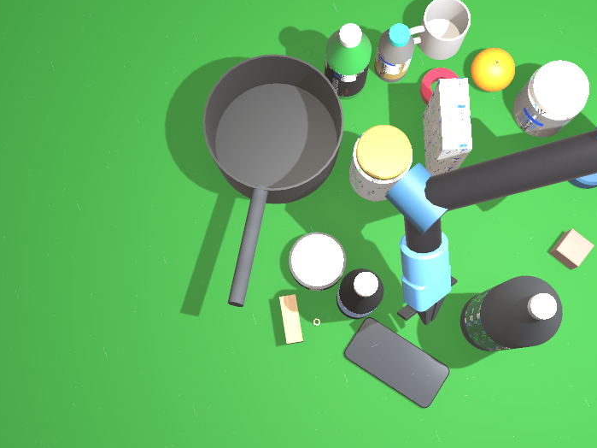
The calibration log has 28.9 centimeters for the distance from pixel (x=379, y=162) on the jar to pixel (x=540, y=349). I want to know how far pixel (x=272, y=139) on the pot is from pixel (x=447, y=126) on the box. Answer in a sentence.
It comes to 22.5 centimeters.
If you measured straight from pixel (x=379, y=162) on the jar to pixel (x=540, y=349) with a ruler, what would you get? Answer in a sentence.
I'll go with the given 28.9 centimeters.
